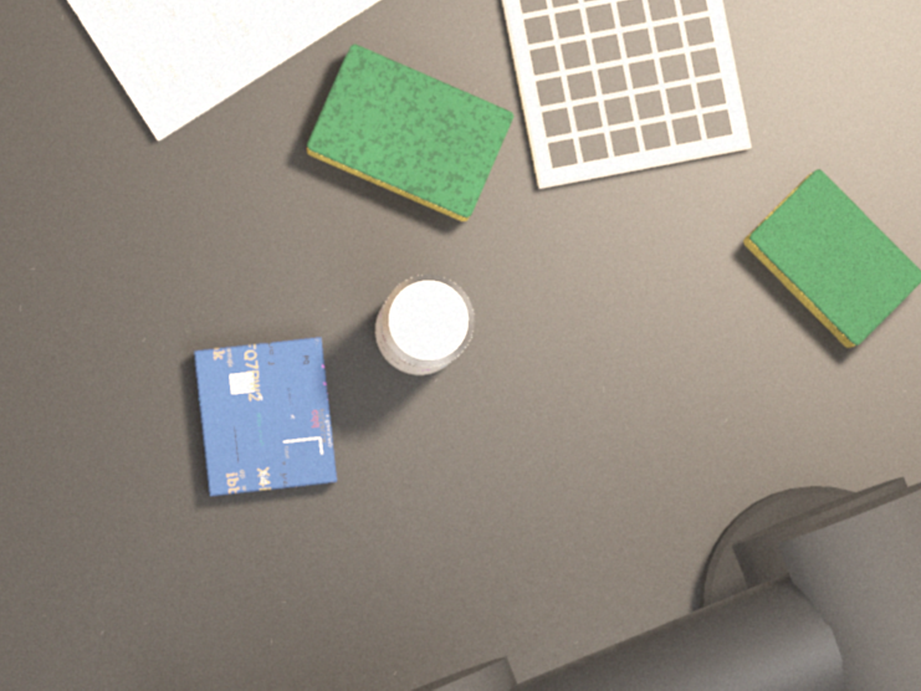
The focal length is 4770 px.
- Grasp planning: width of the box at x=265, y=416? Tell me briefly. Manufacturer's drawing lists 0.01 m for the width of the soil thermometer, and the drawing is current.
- Maybe 0.07 m.
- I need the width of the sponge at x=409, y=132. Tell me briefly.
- Somewhere near 0.07 m.
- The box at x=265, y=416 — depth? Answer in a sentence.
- It's roughly 2.83 m from the lens.
